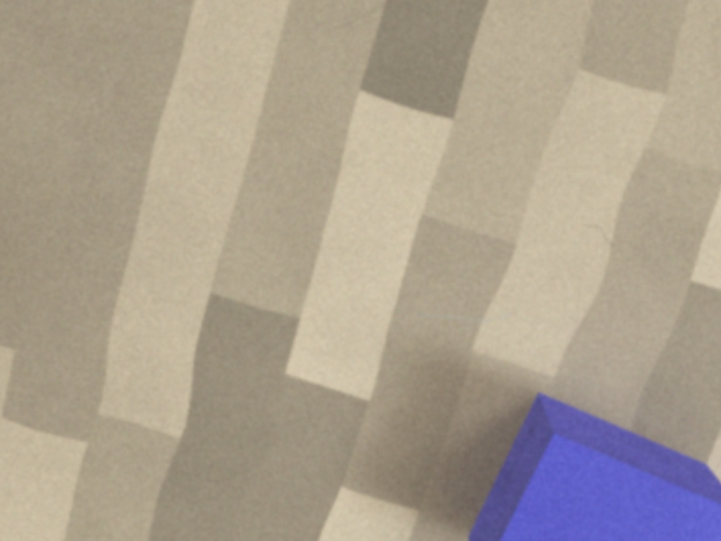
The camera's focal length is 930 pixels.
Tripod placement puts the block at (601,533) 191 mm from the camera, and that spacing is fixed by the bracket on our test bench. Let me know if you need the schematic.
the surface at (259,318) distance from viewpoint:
222 mm
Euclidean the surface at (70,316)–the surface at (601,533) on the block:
132 mm
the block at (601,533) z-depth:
191 mm
